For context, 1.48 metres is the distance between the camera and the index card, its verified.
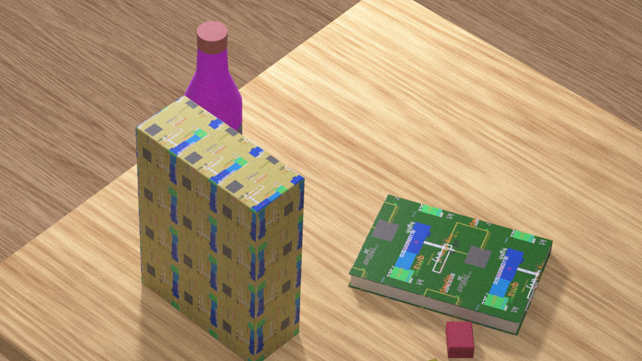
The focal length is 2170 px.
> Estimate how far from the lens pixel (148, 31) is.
around 3.65 metres
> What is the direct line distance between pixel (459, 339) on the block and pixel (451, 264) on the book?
around 0.1 metres
